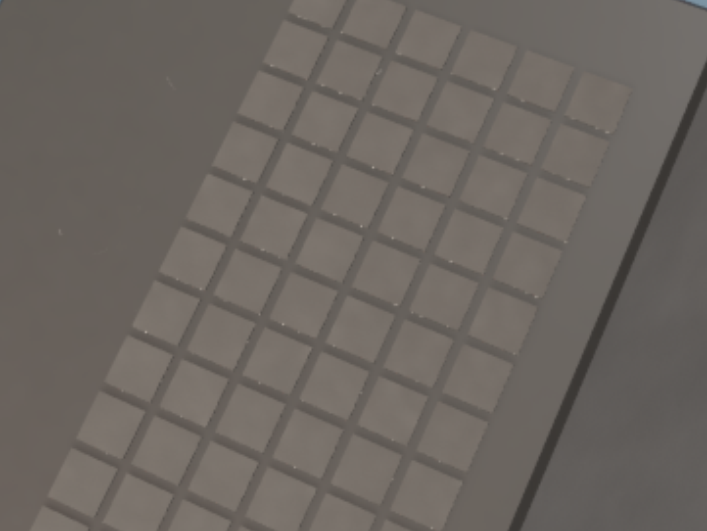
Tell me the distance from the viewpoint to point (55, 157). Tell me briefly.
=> About 51.8 centimeters.
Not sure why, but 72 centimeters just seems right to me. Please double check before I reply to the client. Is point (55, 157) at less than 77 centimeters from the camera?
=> Yes
